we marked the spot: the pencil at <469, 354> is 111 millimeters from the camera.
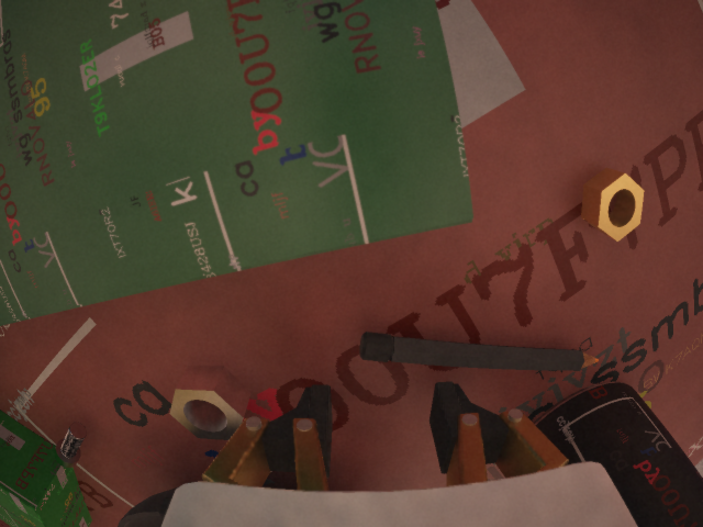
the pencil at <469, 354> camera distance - 111 millimeters
